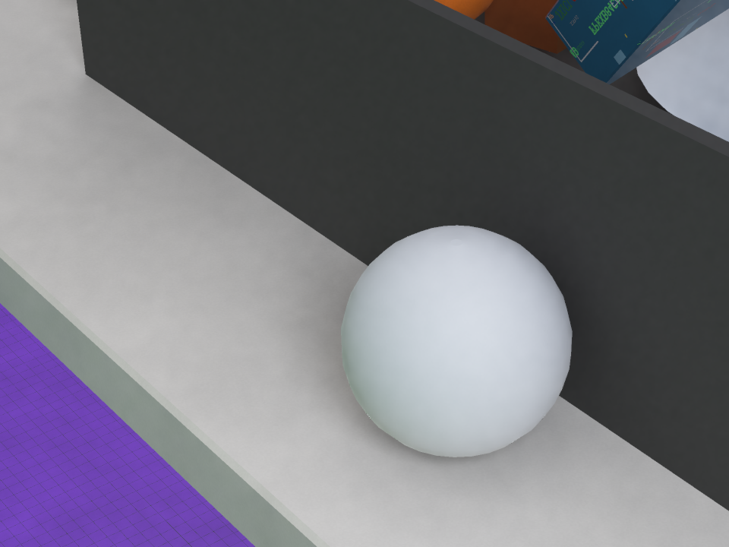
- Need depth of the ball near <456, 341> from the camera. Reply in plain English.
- Along the camera's viewing axis, the ball near <456, 341> is 51.3 cm out.
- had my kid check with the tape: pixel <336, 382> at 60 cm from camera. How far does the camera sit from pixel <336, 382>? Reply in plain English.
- Pixel <336, 382> is at a depth of 60 cm.
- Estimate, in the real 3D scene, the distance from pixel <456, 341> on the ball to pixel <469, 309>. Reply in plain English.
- Pixel <456, 341> on the ball and pixel <469, 309> are 1.1 cm apart.
